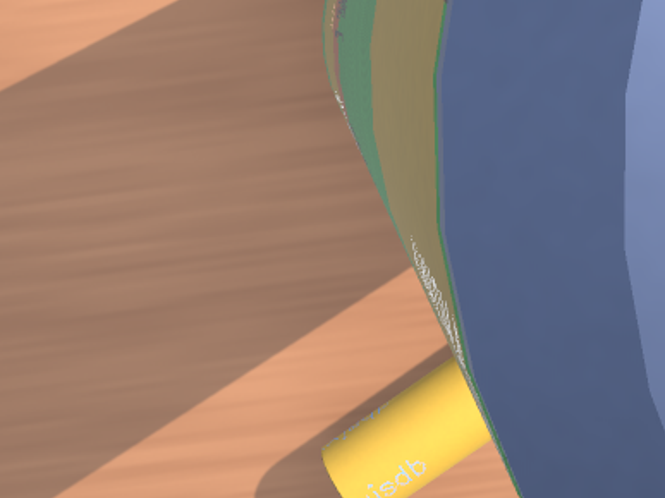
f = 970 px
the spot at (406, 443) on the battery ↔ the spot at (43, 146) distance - 7.5 centimeters
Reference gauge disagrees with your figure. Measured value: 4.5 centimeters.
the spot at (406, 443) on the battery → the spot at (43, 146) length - 4.5 centimeters
